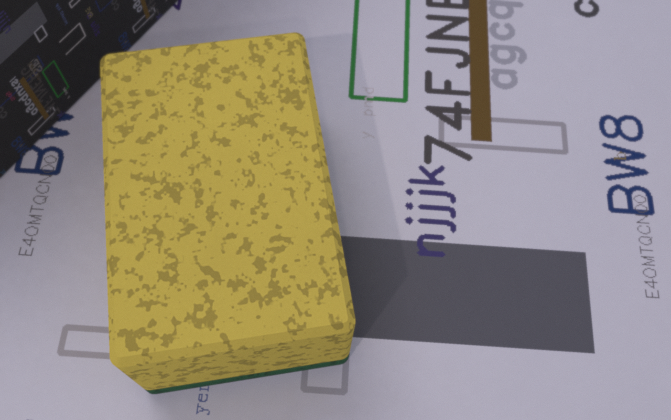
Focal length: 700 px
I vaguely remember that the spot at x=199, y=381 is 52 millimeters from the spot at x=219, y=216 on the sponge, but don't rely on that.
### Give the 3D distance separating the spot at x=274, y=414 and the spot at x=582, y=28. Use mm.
179mm

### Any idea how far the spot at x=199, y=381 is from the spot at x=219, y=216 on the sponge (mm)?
50mm

